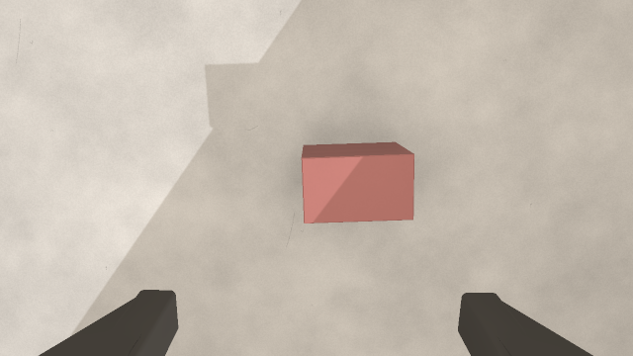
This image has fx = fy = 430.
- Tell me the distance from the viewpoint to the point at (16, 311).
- Roughly 25.6cm.
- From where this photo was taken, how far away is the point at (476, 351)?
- About 10.4cm from the camera.
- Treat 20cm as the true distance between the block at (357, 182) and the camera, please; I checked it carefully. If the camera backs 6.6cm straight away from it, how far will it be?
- That would be 26.6cm.
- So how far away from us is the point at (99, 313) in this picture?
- That's 26.3cm.
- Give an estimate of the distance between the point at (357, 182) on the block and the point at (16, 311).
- 22.5cm
